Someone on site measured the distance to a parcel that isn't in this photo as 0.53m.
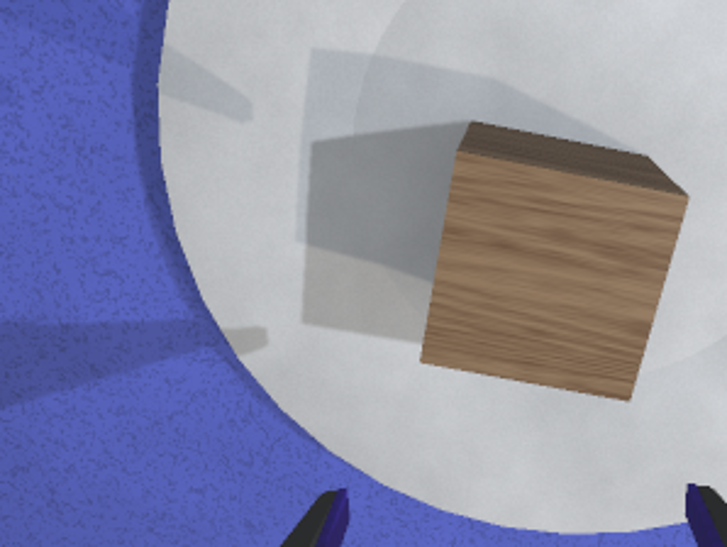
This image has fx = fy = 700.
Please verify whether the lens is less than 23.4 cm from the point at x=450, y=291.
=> Yes
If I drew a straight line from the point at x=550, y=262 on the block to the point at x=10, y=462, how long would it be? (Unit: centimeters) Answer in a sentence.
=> Measured point to point, the point at x=550, y=262 on the block and the point at x=10, y=462 are 21 cm apart.
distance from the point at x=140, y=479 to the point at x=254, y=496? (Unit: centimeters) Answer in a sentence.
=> The segment joining the point at x=140, y=479 and the point at x=254, y=496 has a length of 4 cm.
